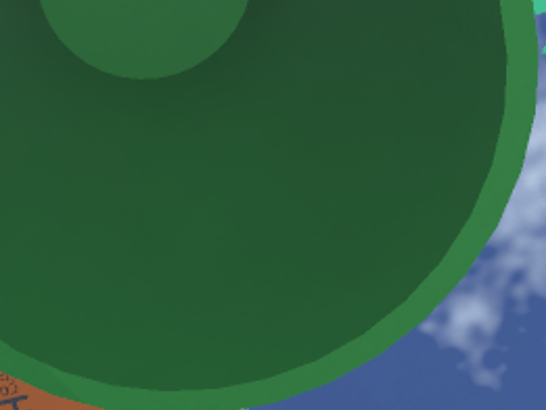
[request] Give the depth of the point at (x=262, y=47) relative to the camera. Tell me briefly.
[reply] About 7.3 inches.
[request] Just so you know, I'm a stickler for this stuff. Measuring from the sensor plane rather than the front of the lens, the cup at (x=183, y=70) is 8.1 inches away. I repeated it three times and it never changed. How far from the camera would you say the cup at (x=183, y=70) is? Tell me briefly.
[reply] 8.1 inches, going by the figure you gave.
